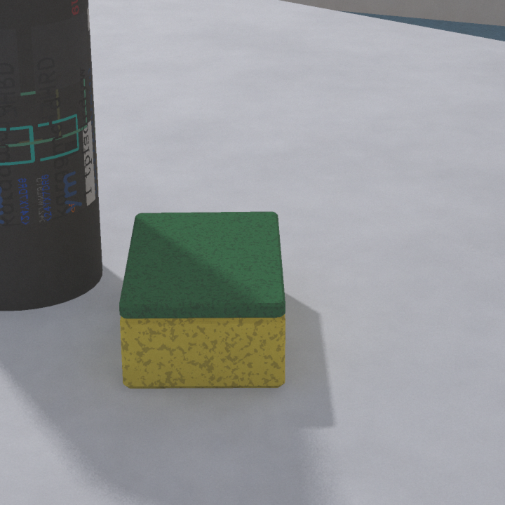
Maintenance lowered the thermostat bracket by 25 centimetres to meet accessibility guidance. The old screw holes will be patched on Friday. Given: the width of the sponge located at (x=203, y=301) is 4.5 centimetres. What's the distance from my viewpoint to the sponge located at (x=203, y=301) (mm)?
366 millimeters
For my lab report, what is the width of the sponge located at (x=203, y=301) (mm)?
45 millimeters
